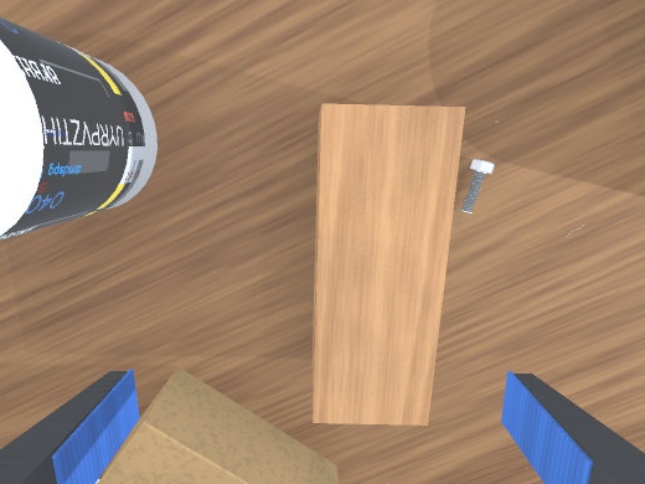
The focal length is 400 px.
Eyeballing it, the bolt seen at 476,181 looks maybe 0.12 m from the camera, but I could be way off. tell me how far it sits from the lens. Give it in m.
0.192
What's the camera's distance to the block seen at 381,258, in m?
0.149
